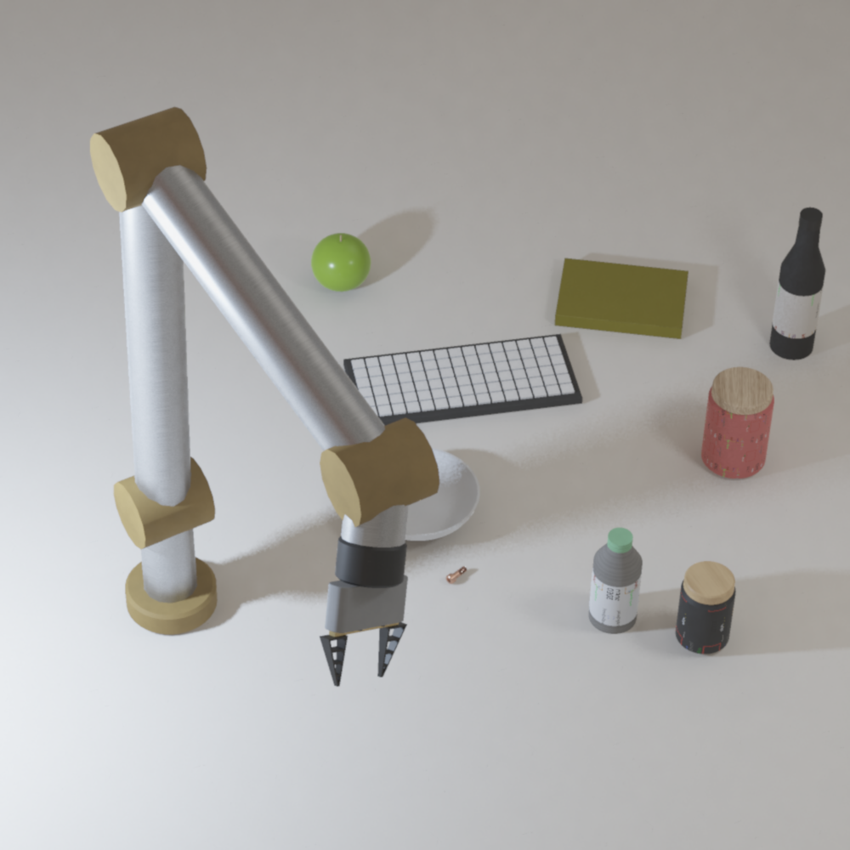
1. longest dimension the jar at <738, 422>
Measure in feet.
0.5ft or so.
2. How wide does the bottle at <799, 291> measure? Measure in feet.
I'd estimate 0.2ft.
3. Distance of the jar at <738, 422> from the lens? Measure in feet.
That's 10.8ft.
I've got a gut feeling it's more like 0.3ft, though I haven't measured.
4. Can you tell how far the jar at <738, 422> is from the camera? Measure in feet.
Somewhere near 10.8ft.
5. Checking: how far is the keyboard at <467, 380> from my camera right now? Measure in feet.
Depth: 11.4ft.
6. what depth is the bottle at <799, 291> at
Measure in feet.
11.3ft from the camera.
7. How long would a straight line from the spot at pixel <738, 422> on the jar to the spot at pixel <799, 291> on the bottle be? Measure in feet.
Roughly 0.8ft.
